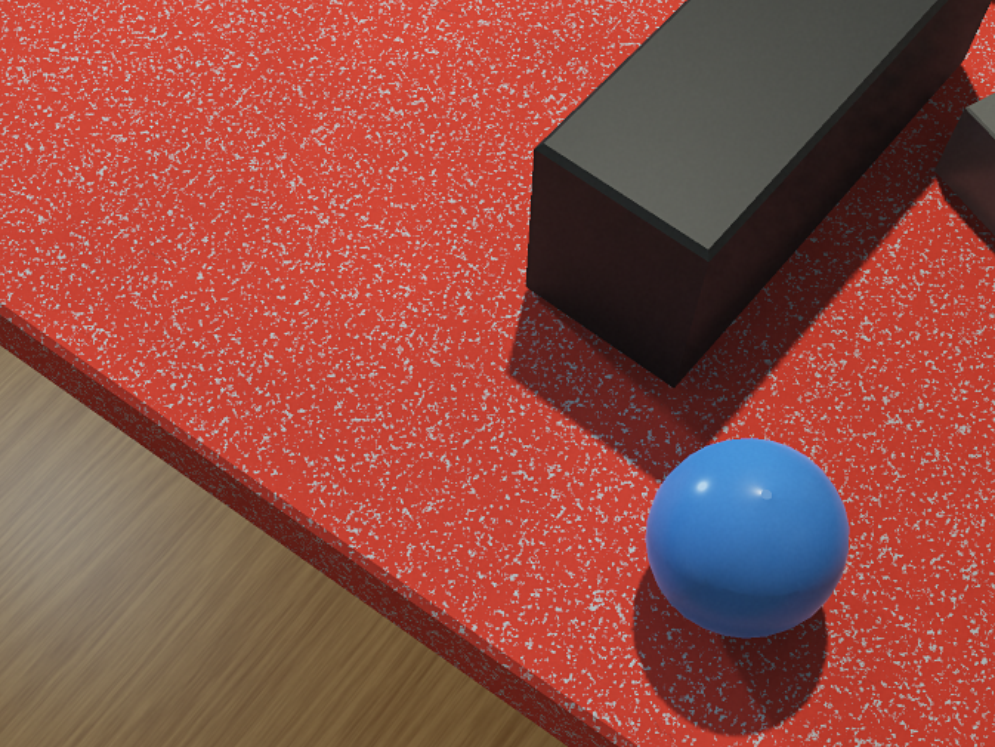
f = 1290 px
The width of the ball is 0.041 metres.
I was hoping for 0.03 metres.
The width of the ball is 0.041 metres.
